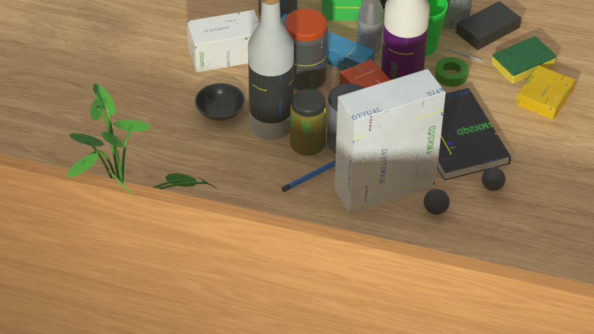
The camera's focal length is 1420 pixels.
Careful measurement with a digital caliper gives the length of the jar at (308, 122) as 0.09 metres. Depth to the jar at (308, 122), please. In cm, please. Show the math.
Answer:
Physical size ≈ 9.0 cm (your figure)
Edge pixels: (308, 89), (308, 155)
Apparent size = 155 - 89 = 66 px
Depth = focal length * physical size / apparent size = 1420 * 9.0 / 66 = 193.6 cm
